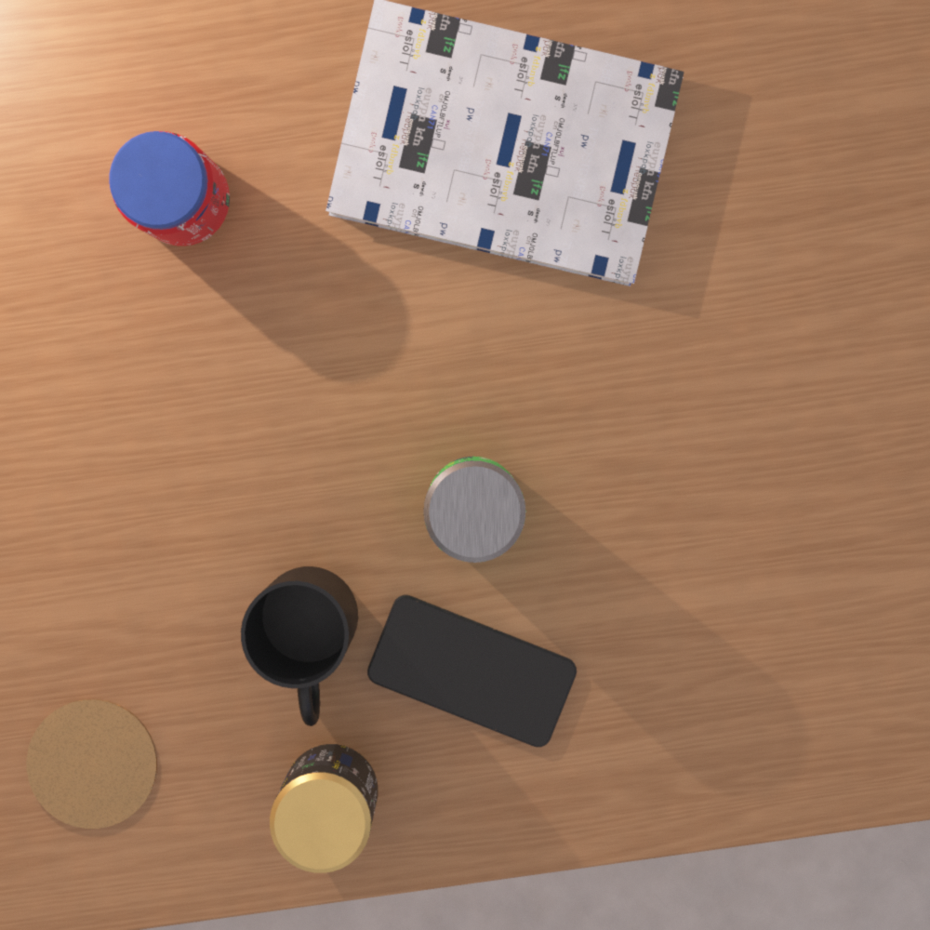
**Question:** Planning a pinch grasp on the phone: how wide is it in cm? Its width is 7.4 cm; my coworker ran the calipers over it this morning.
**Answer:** 7.4 cm

